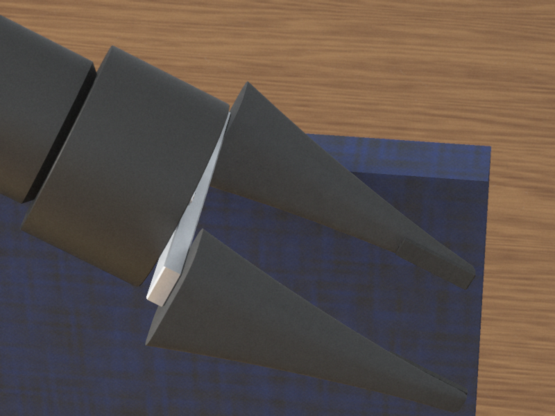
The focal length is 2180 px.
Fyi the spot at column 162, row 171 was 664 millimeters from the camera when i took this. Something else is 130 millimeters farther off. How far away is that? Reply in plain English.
That would be 794 millimeters.
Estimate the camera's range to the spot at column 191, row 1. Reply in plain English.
The depth is 2604 millimeters.
